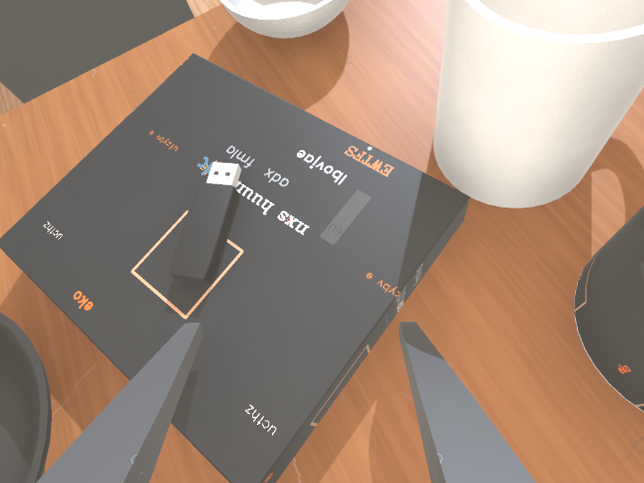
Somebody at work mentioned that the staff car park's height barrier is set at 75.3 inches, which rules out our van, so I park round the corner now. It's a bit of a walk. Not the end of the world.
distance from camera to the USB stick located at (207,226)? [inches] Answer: 6.9 inches
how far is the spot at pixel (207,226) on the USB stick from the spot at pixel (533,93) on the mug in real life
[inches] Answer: 4.8 inches
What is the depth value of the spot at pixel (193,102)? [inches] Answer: 8.6 inches
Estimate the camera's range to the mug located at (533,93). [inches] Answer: 5.2 inches
